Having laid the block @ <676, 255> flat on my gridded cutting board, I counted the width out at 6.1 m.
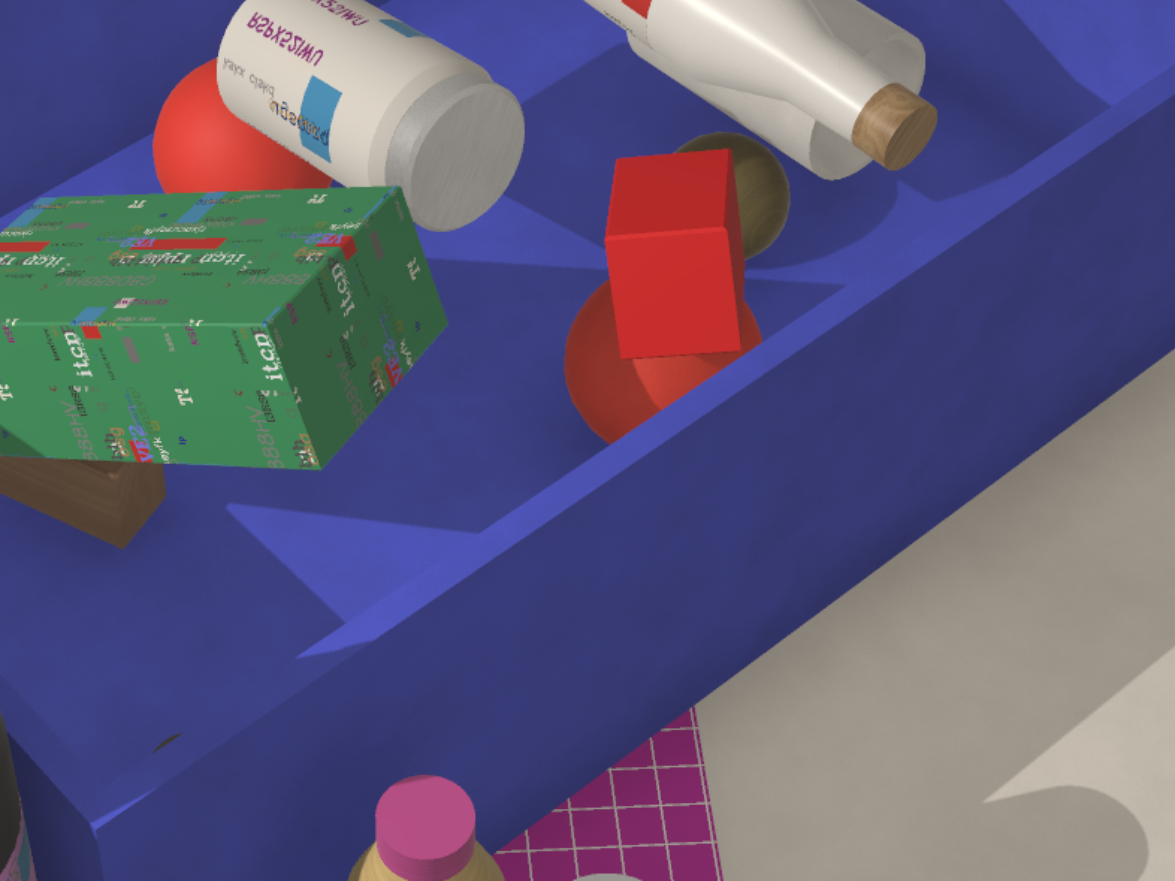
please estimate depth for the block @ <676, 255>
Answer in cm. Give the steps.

6.1 m can't be right, so I'll go by the picture.
Real span ≈ 4.8 cm
Endpoints: (607, 261), (741, 249)
Span in the image = √((741 - 607)² + (261 - 249)²) = 135 px
Focal length ≈ 2690 px
Distance from the camera = focal length · real span / span in the image = 2690 · 4.8 / 135 = 95.6 cm
